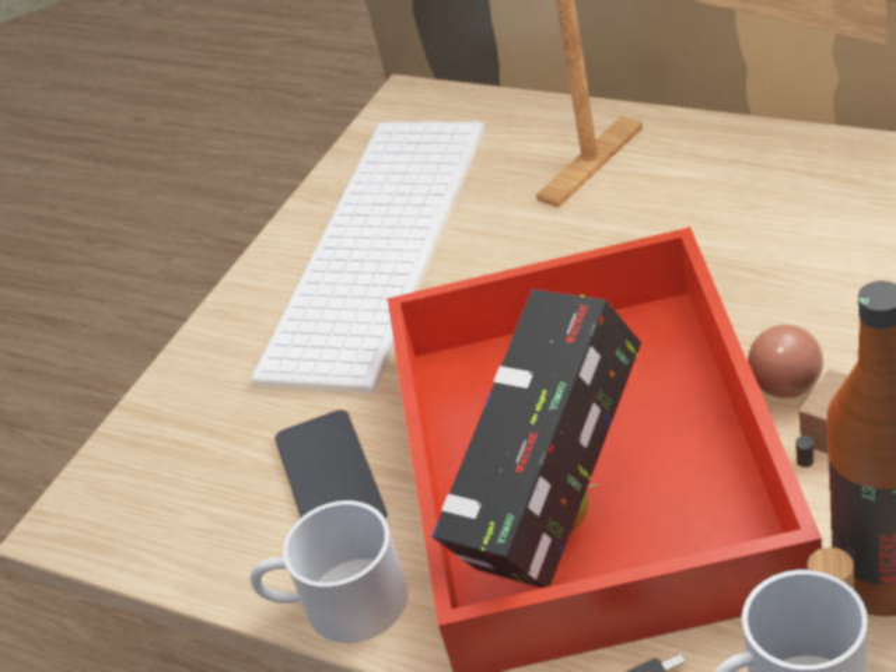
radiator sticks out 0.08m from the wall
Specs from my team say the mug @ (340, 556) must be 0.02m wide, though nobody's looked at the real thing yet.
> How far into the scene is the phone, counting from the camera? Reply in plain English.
1.41m from the camera.
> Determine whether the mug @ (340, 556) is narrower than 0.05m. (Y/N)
N.
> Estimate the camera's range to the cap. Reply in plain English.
The cap sits about 1.29m away.
